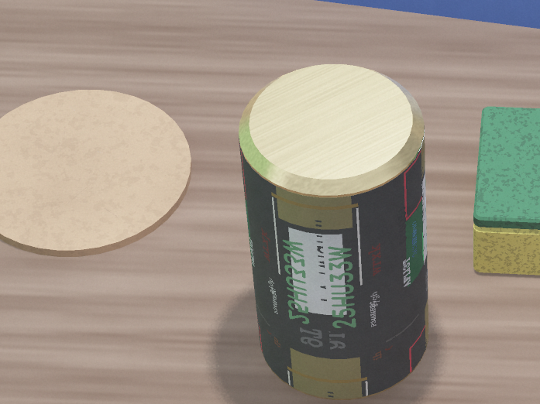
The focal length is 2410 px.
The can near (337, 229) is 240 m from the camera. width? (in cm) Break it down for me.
240 m can't be right, so I'll go by the picture.
Distance from the camera ≈ 87.9 cm
Edge pixels: (249, 234), (426, 229)
Apparent size = sqrt((426 - 249)^2 + (234 - 229)^2) = 177 px
True size = distance from the camera * apparent size / focal length = 87.9 * 177 / 2410 = 6.5 cm
